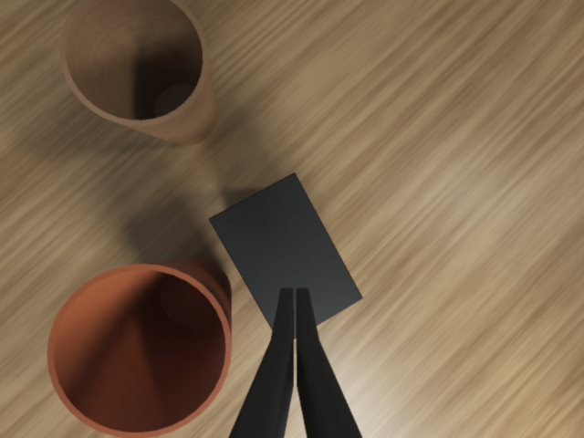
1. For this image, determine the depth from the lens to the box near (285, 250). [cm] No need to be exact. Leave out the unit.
15
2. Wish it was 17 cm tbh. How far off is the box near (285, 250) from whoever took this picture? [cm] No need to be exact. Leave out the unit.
15
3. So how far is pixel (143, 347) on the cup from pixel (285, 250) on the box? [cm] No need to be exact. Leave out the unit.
12
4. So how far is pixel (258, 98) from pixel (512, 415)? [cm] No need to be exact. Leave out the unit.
39
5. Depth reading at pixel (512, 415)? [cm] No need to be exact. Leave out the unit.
25
